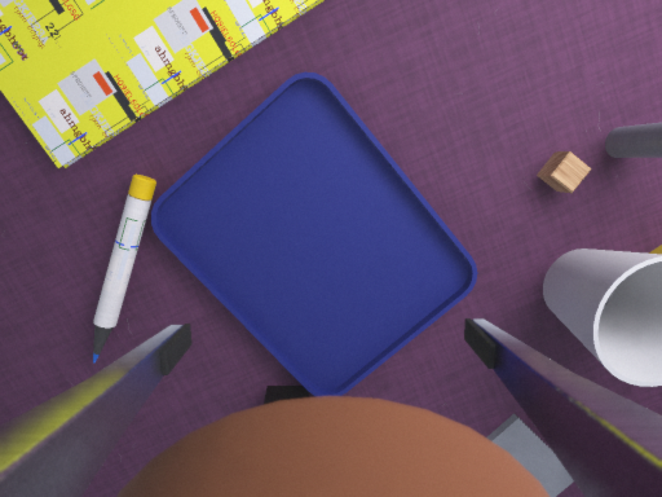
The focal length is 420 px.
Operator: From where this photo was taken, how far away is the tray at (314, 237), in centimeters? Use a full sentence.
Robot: The distance between the lens and the tray at (314, 237) is 31.1 centimetres.
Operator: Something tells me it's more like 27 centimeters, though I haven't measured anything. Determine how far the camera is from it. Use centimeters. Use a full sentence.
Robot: The depth of the tray at (314, 237) is 31.1 centimetres.
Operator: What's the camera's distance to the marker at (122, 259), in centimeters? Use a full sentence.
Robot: The depth of the marker at (122, 259) is 29.6 centimetres.
